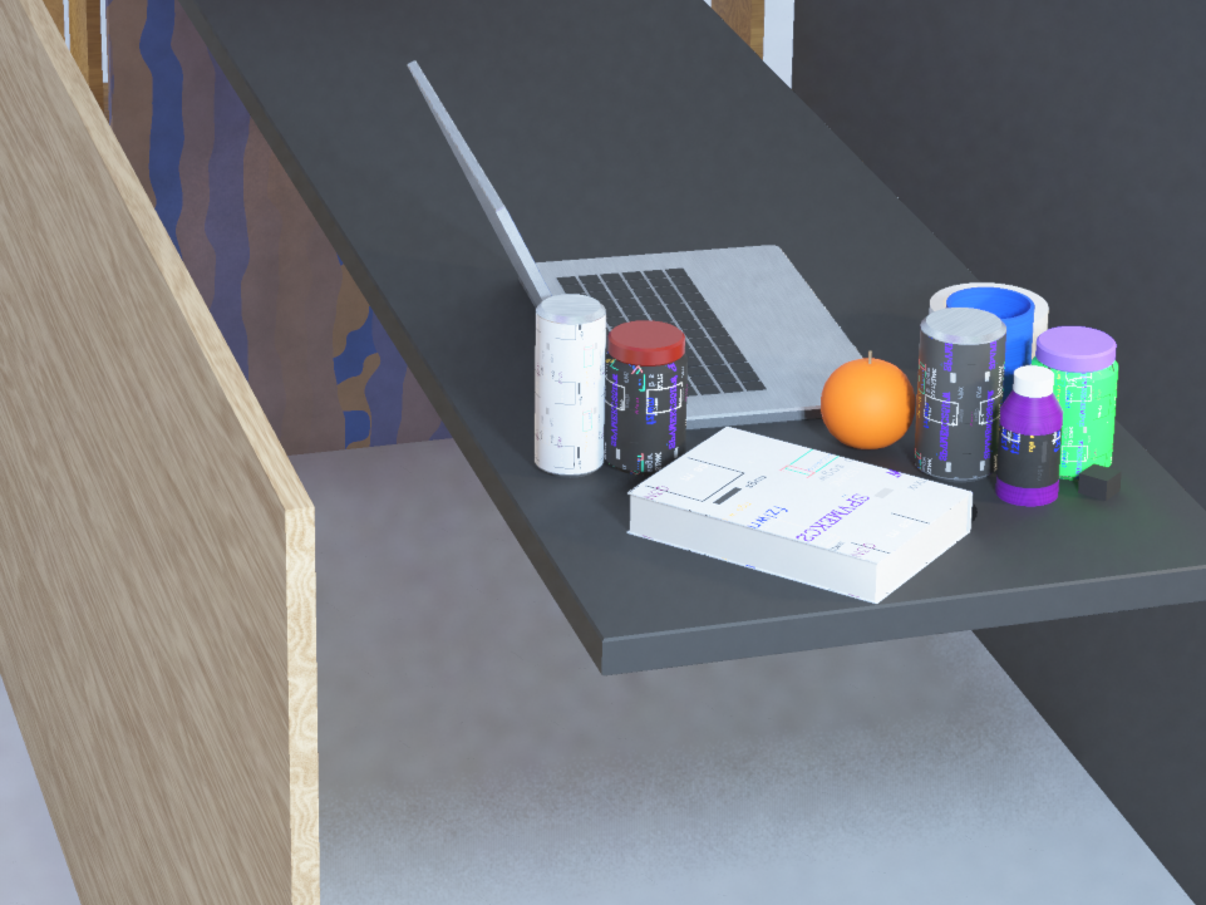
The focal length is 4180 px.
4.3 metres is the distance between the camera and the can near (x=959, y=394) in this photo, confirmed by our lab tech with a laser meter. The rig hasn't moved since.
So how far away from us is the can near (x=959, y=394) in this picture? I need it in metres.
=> 4.3 m
